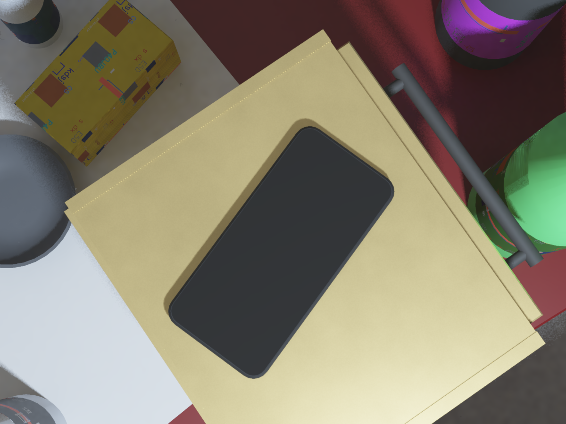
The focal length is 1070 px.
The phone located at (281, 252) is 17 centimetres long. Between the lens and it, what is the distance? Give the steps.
Physical span: about 17.0 cm, as given
Edge pixels: (209, 349), (354, 154)
Apparent span = sqrt((354 - 209)^2 + (349 - 154)^2) = 243 px
Distance = focal length * physical span / apparent span = 1070 * 17.0 / 243 = 74.9 cm
